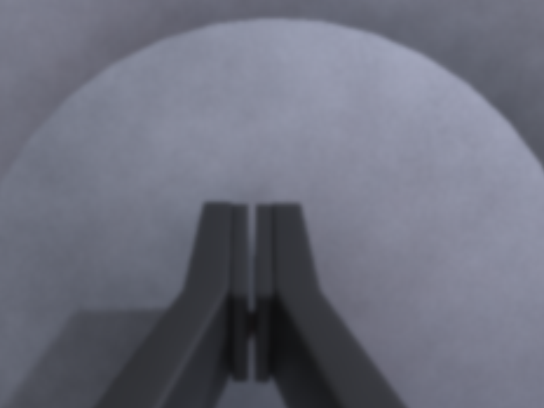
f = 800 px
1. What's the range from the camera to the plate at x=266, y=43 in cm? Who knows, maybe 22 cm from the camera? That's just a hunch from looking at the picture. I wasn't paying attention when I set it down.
14.2 cm.
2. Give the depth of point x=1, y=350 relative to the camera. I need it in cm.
14.1 cm.
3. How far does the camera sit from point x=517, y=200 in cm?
14.5 cm.
